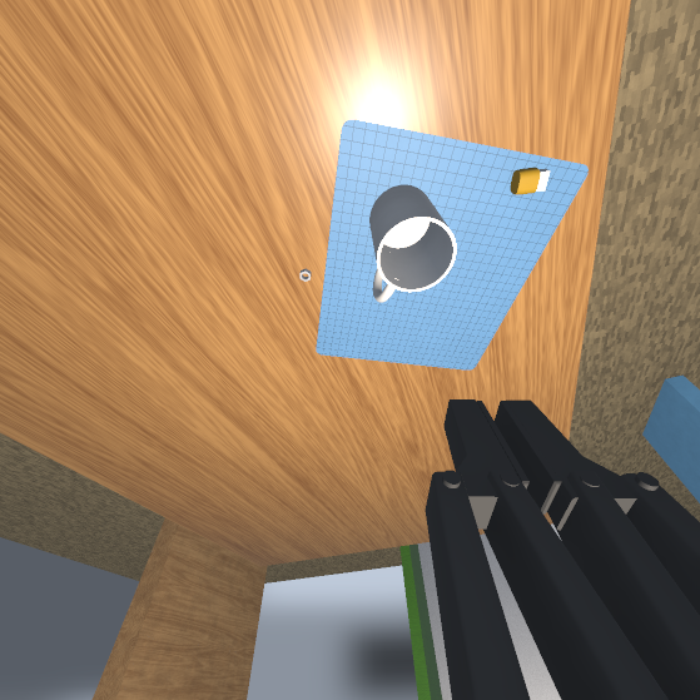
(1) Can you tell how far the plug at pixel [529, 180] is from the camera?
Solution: 30.6 centimetres.
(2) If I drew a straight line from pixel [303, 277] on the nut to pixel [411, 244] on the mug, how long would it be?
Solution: 13.4 centimetres.
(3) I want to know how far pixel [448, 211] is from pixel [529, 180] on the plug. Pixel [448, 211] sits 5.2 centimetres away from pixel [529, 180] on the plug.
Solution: 5.2 centimetres.
